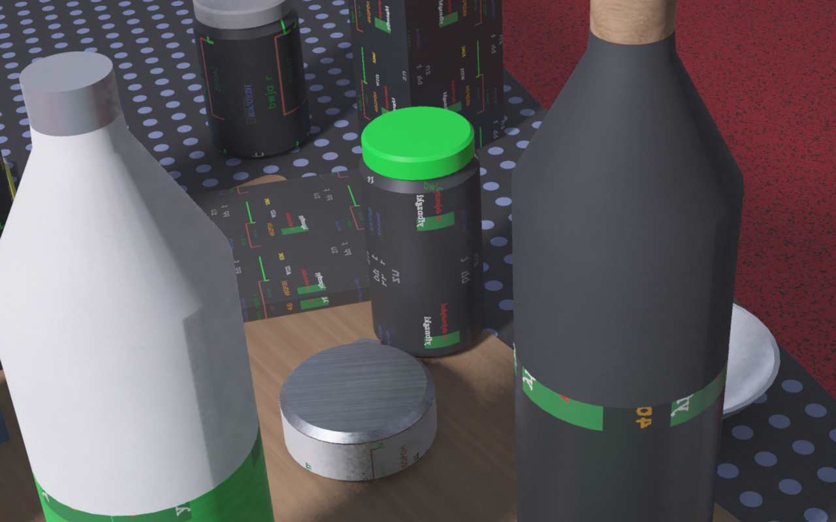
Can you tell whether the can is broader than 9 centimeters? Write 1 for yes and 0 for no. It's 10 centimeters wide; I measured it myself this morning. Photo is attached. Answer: 1.
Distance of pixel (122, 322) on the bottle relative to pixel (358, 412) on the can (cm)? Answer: 34 centimeters.
